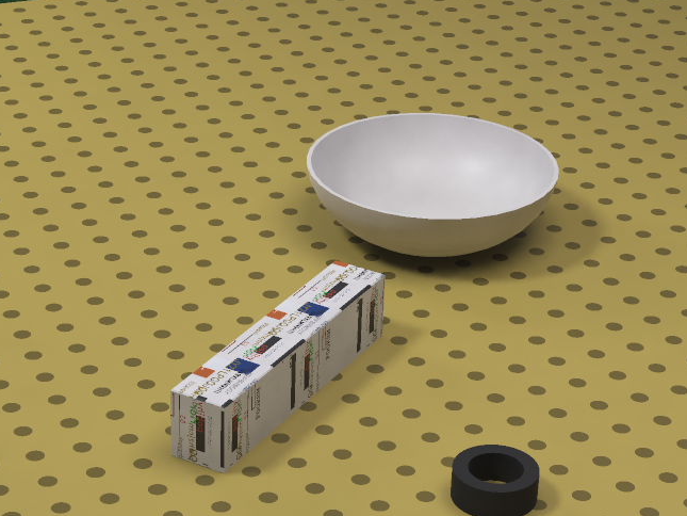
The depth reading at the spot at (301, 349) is 1.3 meters.
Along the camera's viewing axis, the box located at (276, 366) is 1.2 meters out.
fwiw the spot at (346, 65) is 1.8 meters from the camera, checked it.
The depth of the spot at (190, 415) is 1.2 meters.
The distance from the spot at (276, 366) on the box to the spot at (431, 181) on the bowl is 0.4 meters.
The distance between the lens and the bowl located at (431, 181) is 1.6 meters.
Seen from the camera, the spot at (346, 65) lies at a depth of 1.8 meters.
